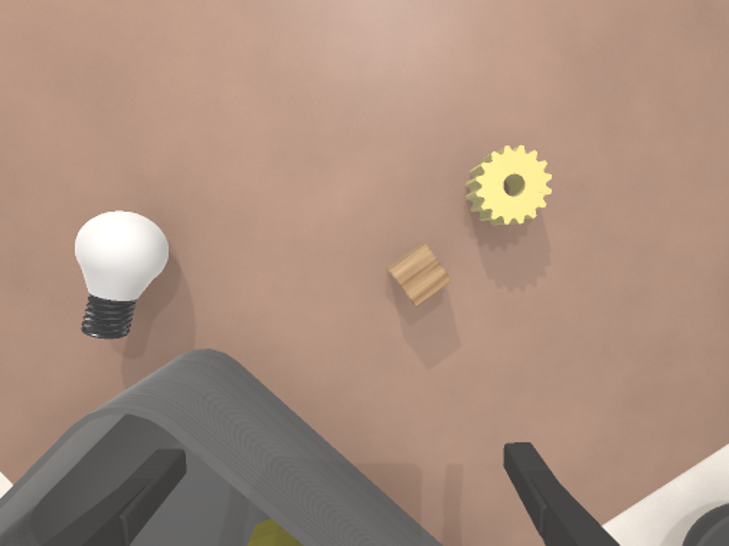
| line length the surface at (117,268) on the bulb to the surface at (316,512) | 4.7 inches |
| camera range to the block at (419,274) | 6.2 inches |
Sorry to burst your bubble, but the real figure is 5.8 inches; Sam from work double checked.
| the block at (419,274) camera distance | 5.8 inches |
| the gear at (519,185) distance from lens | 5.9 inches |
